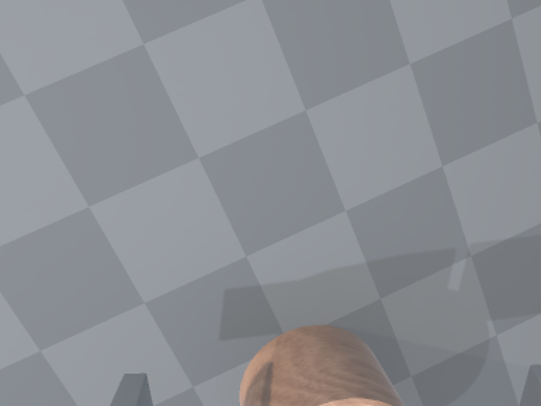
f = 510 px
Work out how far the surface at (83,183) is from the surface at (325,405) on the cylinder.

It's about 7.4 centimetres.

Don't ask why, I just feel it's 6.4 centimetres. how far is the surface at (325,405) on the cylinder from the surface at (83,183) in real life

Roughly 7.4 centimetres.

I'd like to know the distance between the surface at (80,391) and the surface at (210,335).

3.6 centimetres or so.

